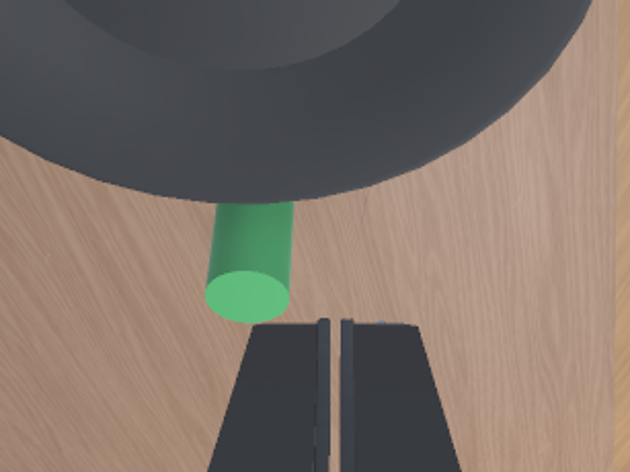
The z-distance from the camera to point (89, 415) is 55.5 centimeters.
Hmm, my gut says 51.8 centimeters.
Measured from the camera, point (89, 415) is 55.5 centimeters away.
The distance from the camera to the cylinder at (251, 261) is 38.1 centimeters.
